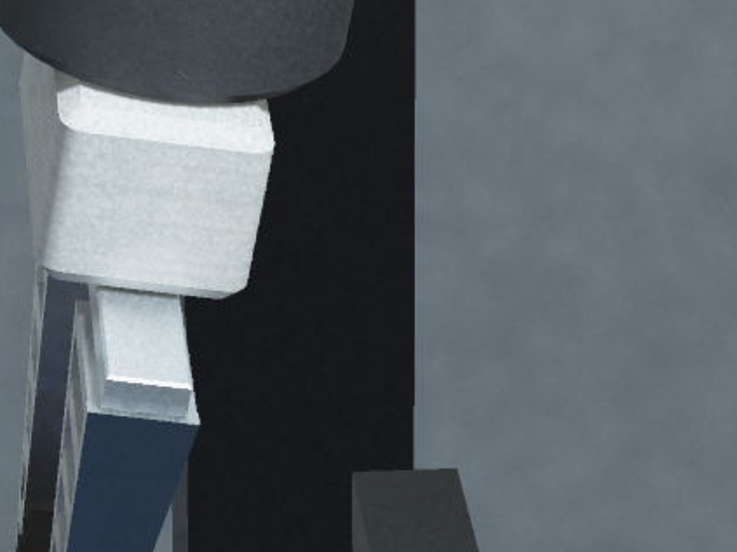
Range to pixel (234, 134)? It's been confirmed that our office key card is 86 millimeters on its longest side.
854 millimeters.
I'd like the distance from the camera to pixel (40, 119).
878 millimeters.
